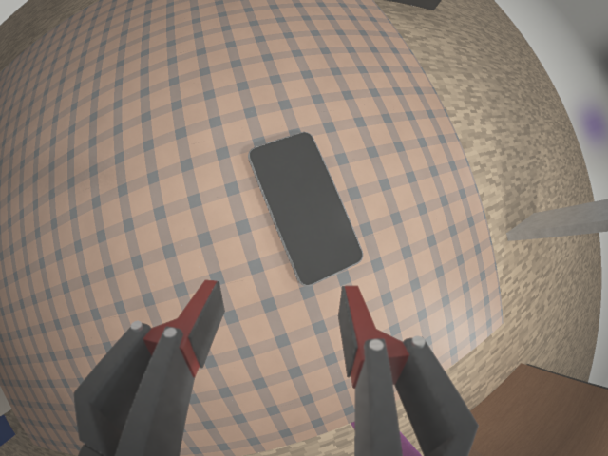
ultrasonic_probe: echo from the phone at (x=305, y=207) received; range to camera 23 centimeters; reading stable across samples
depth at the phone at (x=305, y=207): 23 centimeters.
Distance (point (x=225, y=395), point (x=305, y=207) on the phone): 21.1 centimeters.
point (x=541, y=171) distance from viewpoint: 127.2 centimeters.
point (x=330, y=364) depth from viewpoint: 22.6 centimeters.
